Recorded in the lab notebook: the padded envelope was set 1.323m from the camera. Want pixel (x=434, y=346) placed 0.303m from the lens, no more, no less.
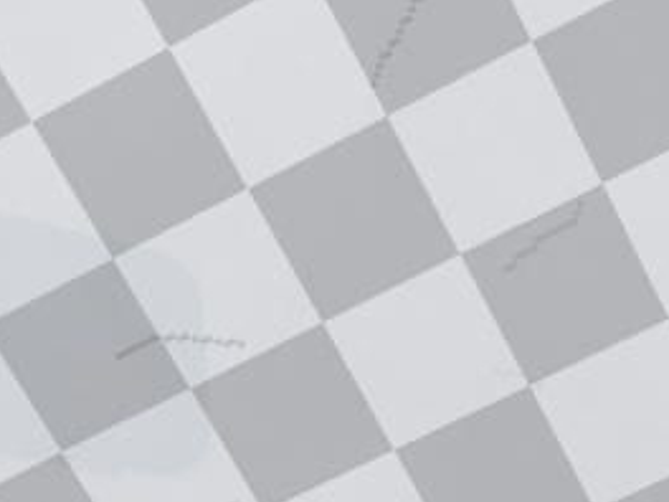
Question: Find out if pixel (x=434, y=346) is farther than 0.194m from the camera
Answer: No

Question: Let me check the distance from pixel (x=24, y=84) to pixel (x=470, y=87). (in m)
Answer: 0.038

